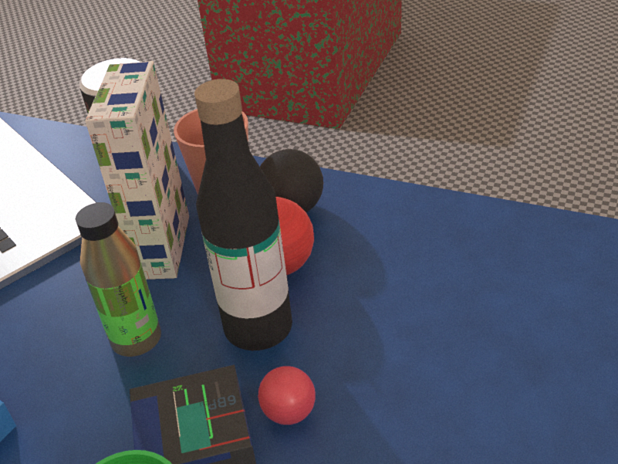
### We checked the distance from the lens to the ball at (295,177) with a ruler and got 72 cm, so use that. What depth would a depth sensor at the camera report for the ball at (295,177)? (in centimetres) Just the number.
72

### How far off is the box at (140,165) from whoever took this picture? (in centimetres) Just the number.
63

